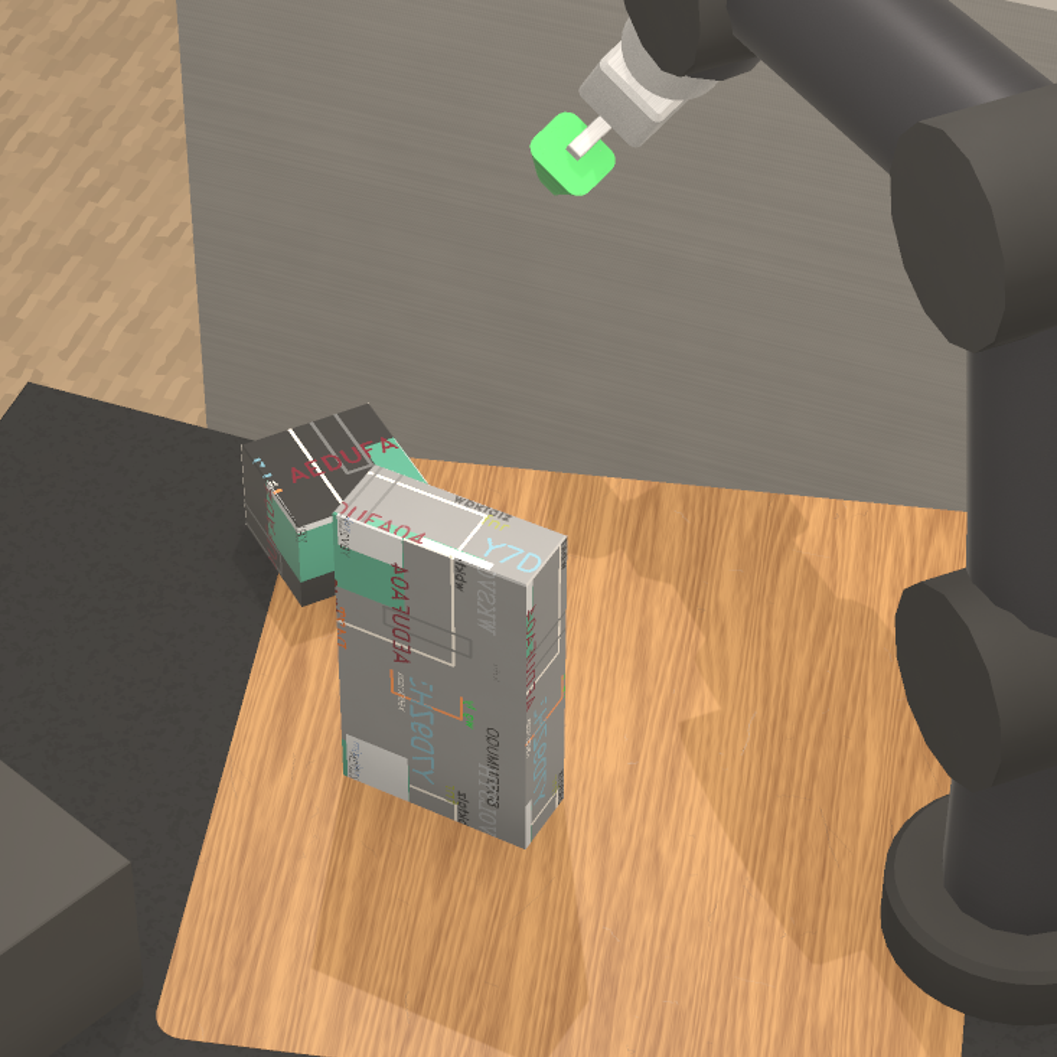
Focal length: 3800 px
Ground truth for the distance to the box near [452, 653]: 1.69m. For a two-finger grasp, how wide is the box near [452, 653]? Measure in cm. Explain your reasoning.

Distance from the camera = 169.0 cm, as given
Opposite edges: (339, 656), (564, 656)
Size in the image = 564 - 339 = 225 px
True size = distance from the camera · size in the image / focal length = 169.0 · 225 / 3800 = 10.0 cm
